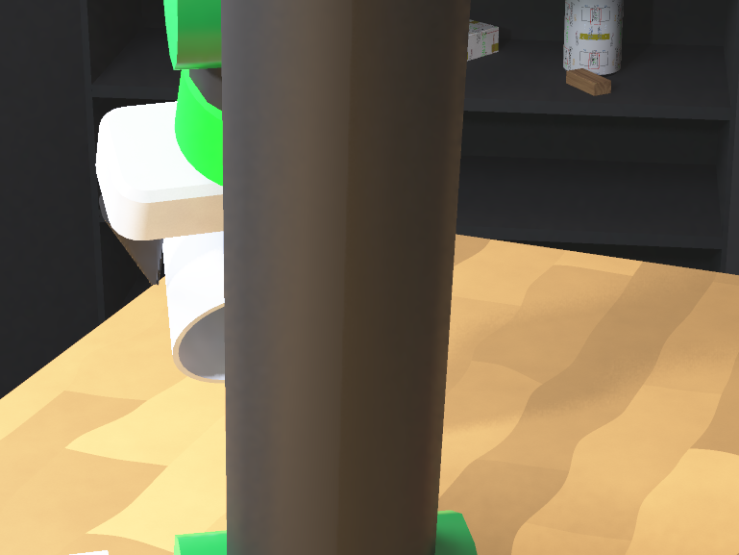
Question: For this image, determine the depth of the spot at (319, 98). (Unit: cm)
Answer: Around 54.5 centimetres.

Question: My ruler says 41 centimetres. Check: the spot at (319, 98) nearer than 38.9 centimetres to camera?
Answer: No.

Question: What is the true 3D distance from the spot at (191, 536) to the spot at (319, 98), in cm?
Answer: Around 16.2 centimetres.

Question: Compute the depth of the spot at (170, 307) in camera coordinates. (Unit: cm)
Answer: Around 73.5 centimetres.

